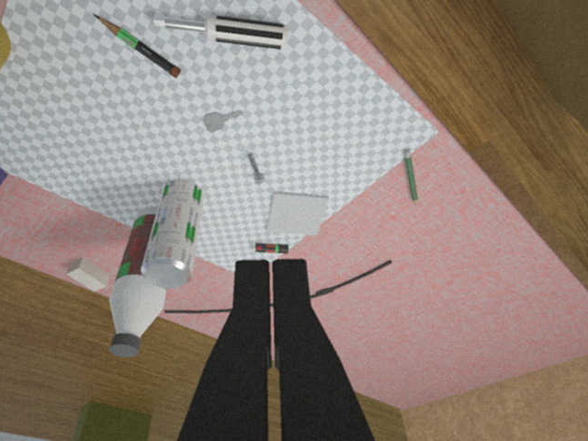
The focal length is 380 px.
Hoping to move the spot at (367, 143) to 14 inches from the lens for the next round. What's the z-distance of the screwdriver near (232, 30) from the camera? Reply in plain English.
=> Relative to the camera, the screwdriver near (232, 30) sits at a depth of 12.9 inches.
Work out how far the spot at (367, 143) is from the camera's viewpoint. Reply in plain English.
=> The depth of the spot at (367, 143) is 17.8 inches.
